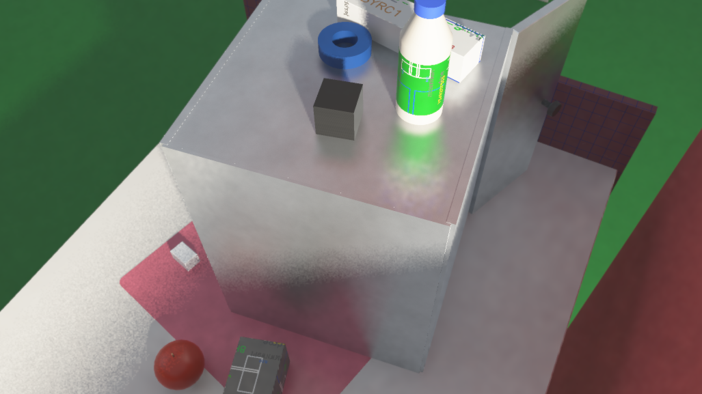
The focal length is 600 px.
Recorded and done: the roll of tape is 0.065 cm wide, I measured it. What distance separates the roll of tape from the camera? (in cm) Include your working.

0.065 cm can't be right, so I'll go by the picture.
Physical span ≈ 6.5 cm
Edge pixels: (318, 45), (371, 45)
Span in the image = 371 - 318 = 53 px
Distance from the camera = focal length × physical span / span in the image = 600 × 6.5 / 53 = 73.6 cm
